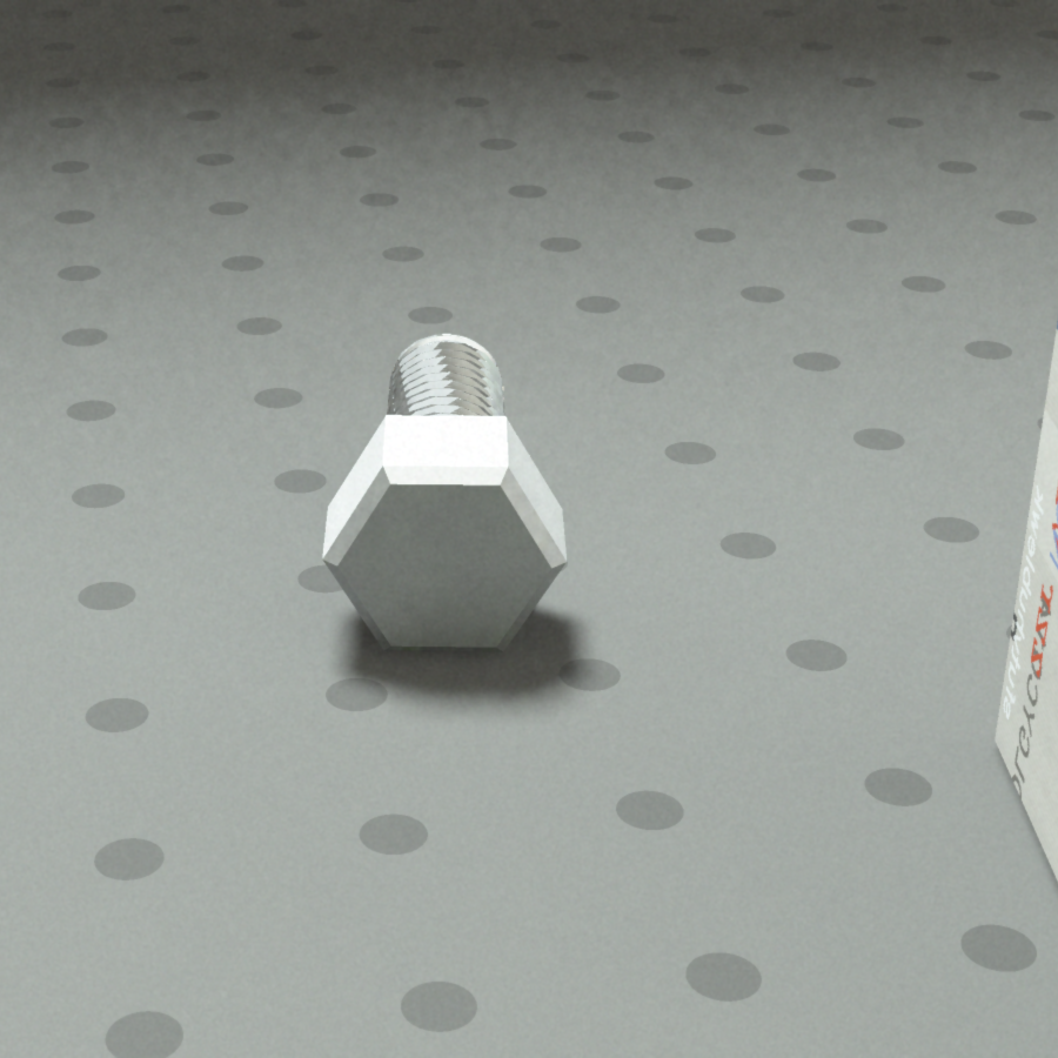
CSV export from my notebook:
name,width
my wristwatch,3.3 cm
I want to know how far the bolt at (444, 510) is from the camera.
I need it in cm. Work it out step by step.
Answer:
Physical size ~ 2.8 cm
Edge pixels: (357, 462), (566, 559)
Apparent size = sqrt((566 - 357)**2 + (559 - 462)**2) = 230 px
Focal length ~ 2220 px
Depth = focal length * physical size / apparent size = 2220 * 2.8 / 230 = 27.0 cm
